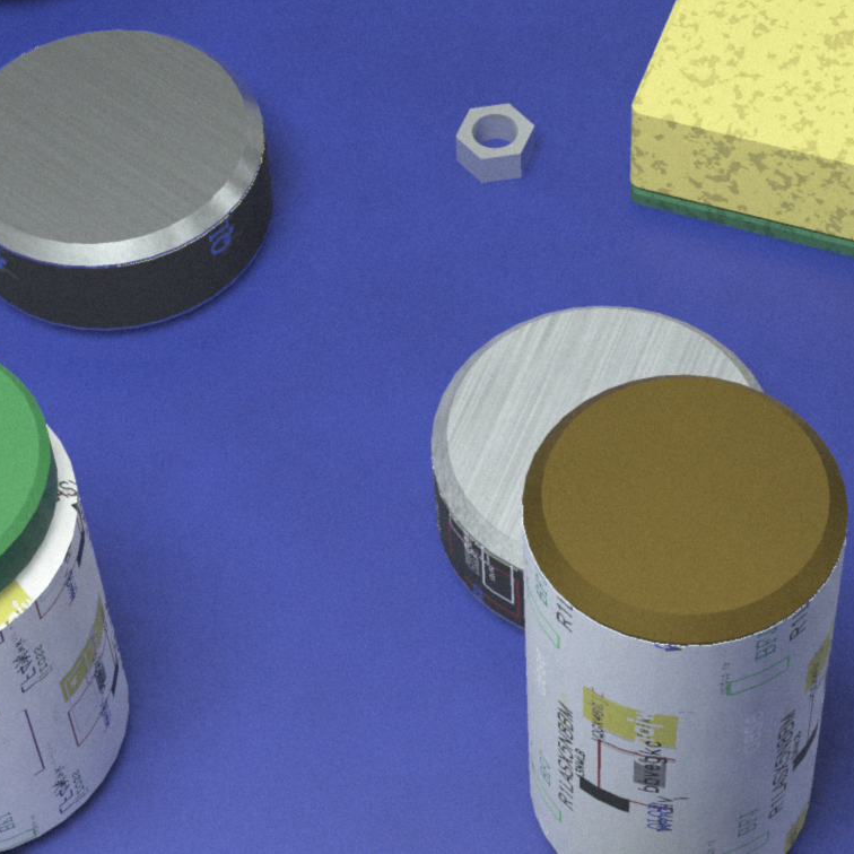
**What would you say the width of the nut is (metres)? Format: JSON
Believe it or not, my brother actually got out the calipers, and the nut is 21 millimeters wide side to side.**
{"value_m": 0.021}

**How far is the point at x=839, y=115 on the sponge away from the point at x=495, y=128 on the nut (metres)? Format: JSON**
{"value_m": 0.101}

